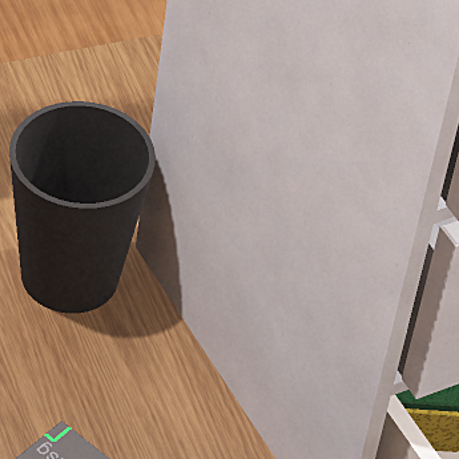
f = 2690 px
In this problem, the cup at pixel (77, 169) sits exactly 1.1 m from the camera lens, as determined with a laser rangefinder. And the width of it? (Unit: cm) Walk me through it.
Depth ≈ 110.0 cm (your figure)
Endpoints: (15, 212), (143, 200)
Apparent size = √((143 − 15)² + (212 − 200)²) = 129 px
Actual size = depth × apparent size ÷ focal length = 110.0 × 129 ÷ 2690 = 5.3 cm
